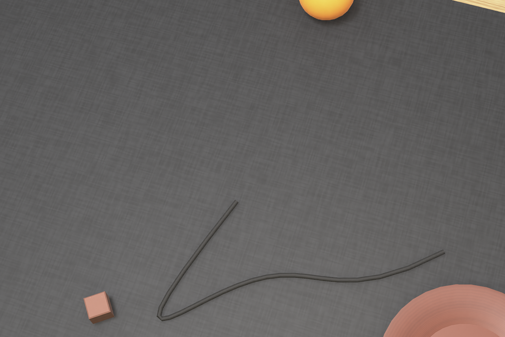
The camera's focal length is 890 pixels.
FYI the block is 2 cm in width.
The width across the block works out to 2 cm.
